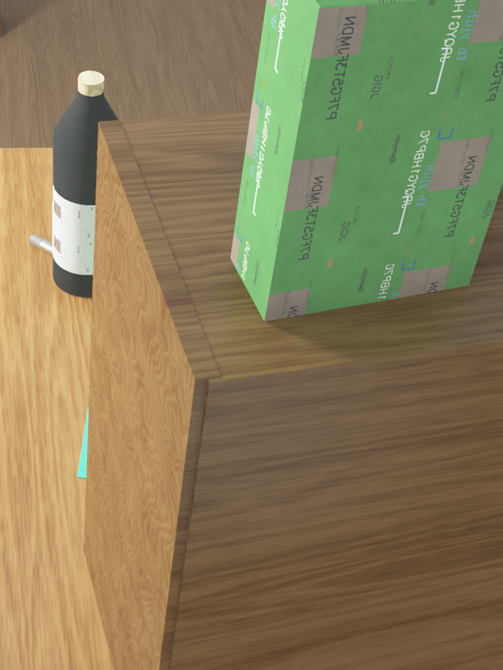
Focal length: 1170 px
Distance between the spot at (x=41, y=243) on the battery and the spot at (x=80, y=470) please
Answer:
Around 39.7 centimetres, point to point.
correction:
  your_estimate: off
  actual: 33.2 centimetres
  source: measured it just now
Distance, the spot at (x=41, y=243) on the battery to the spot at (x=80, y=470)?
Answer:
33.2 centimetres
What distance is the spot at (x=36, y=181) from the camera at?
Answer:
It's 145.4 centimetres away.
